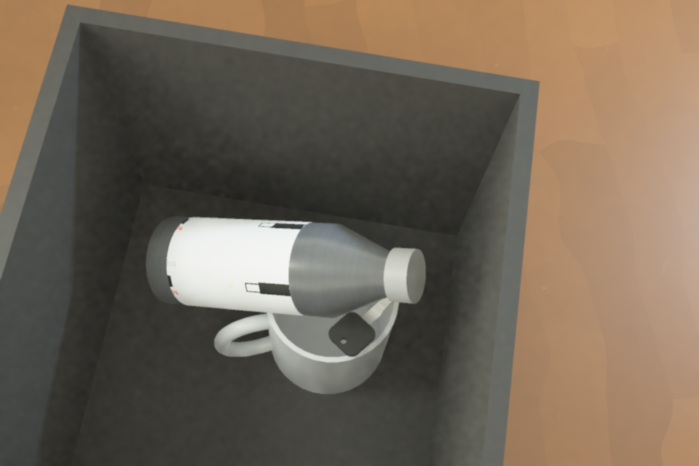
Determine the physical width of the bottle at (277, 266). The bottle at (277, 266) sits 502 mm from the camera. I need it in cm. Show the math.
Depth = 50.2 cm (given)
Edges: (282, 313), (289, 221)
Span in pixels = √((289 - 282)² + (313 - 221)²) = 92 px
Focal length ≈ 930 px
Real span = depth · span in pixels / focal length = 50.2 · 92 / 930 = 5.0 cm
